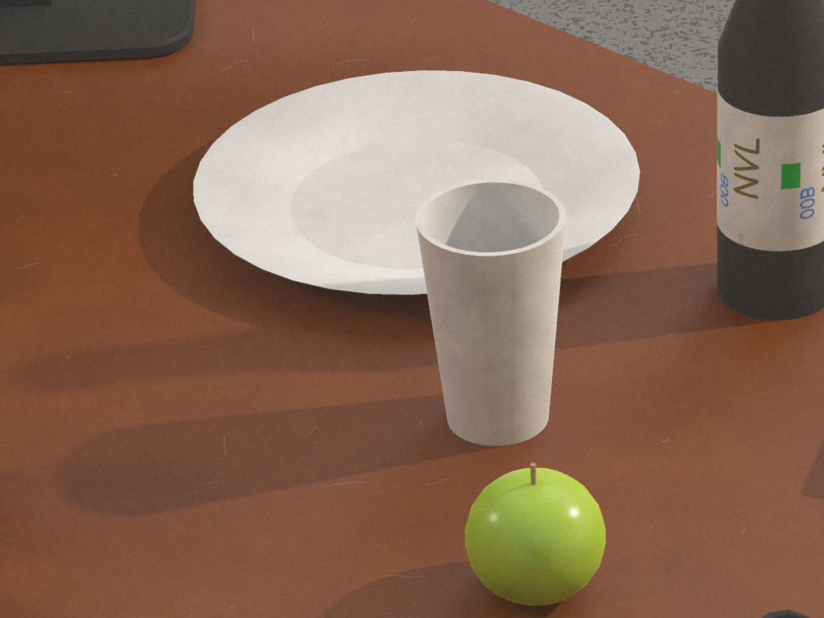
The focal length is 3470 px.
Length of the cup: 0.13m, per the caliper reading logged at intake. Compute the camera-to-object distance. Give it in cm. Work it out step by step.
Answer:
Actual span ≈ 13.0 cm (your figure)
Edges: (484, 180), (526, 439)
Span in pixels = sqrt((526 - 484)^2 + (439 - 180)^2) = 262 px
Depth = focal length * actual span / span in pixels = 3470 * 13.0 / 262 = 172.2 cm
